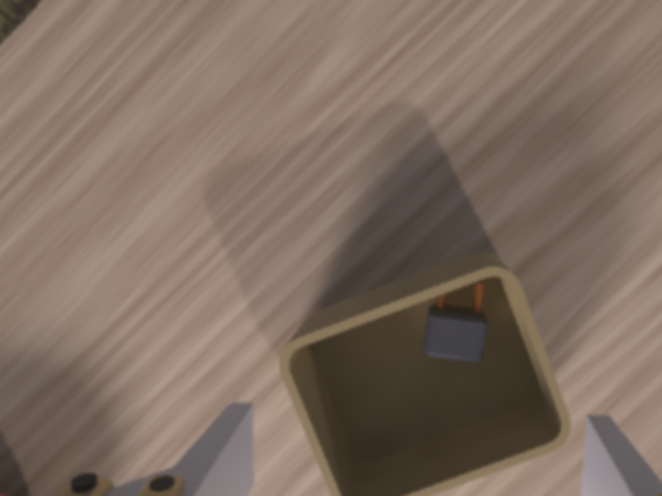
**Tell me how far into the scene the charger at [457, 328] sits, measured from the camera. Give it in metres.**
0.299 m

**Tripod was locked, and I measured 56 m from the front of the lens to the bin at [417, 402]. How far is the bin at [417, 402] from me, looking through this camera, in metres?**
About 0.332 m, going by the photo. Is 56 m a typo?

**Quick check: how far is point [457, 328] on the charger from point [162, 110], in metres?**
0.199 m

